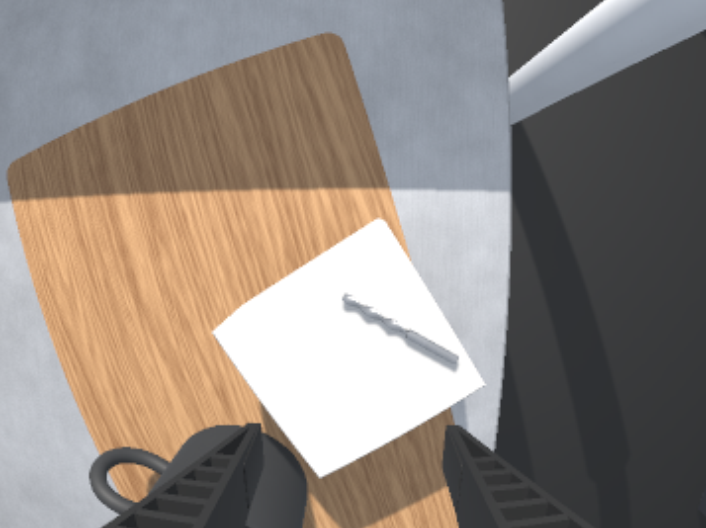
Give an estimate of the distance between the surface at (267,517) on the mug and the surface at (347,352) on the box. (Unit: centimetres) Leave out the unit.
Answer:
9
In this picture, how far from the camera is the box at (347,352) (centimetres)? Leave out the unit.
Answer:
19.6
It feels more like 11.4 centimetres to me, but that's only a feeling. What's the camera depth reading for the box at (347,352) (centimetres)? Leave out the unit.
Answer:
19.6
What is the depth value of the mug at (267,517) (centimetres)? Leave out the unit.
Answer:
19.6
